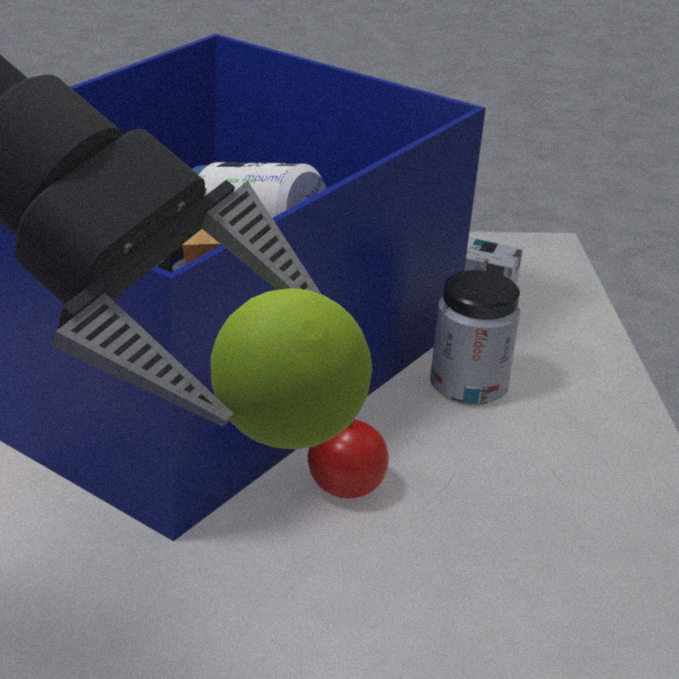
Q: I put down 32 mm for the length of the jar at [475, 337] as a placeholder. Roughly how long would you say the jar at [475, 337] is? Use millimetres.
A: 114 mm
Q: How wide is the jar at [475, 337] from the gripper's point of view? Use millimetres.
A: 65 mm
